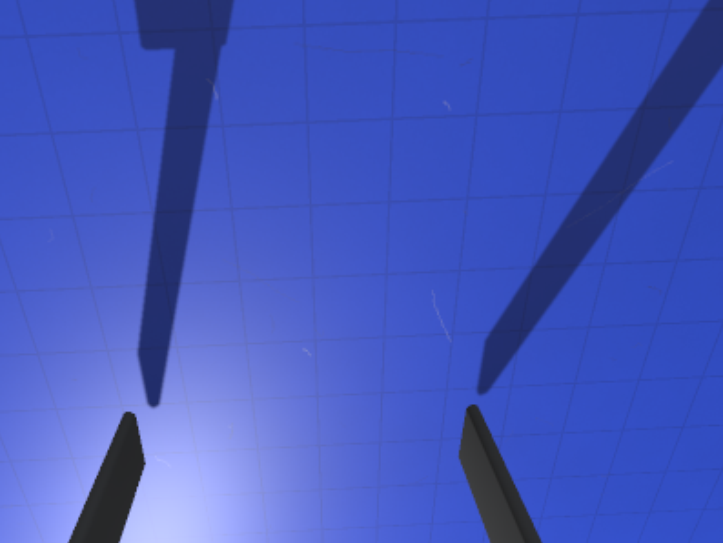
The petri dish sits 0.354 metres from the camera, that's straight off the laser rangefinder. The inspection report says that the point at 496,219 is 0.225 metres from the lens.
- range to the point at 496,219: 0.225 metres
